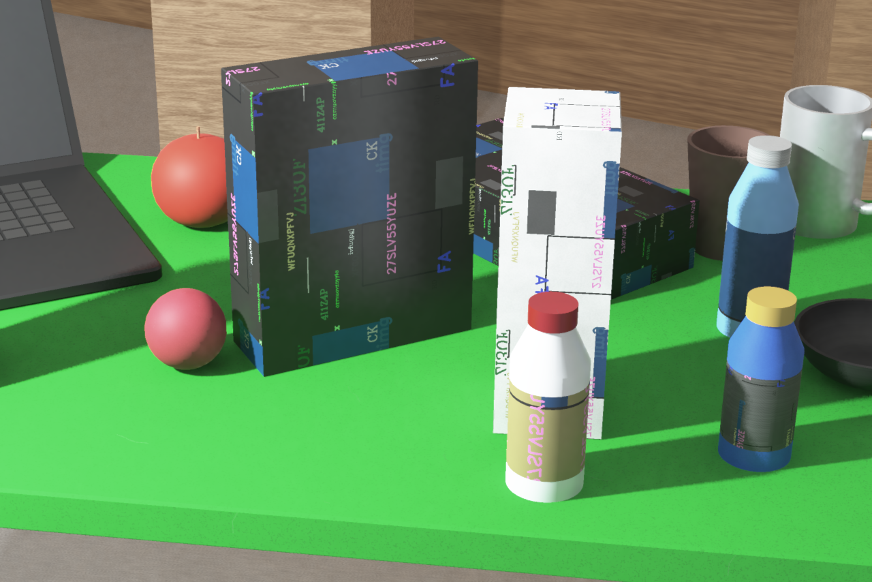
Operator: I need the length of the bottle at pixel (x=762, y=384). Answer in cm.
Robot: 11.9
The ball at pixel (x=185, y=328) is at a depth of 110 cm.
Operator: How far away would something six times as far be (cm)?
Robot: 660
